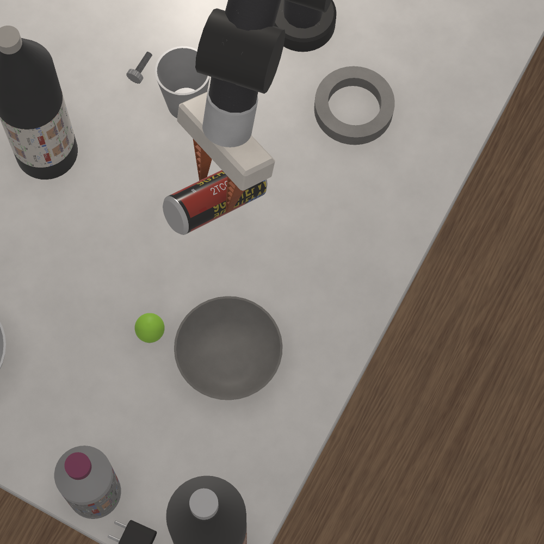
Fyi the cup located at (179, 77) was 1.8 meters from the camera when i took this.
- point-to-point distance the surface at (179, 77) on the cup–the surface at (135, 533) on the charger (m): 0.64
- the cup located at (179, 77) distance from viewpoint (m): 1.8
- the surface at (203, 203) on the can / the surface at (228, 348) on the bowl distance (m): 0.22
